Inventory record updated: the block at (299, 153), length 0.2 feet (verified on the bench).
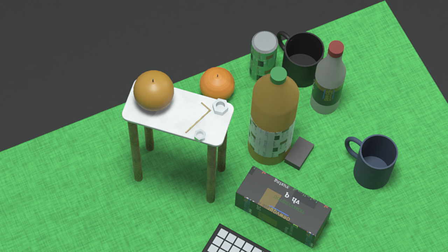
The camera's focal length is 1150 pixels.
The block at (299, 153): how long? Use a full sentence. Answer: The longest visible dimension of the block at (299, 153) is 0.2 feet.
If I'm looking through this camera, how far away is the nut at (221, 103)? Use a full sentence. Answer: Measured from the camera, the nut at (221, 103) is 6.5 feet away.
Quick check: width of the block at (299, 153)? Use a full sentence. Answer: The block at (299, 153) has a width of 0.1 feet.
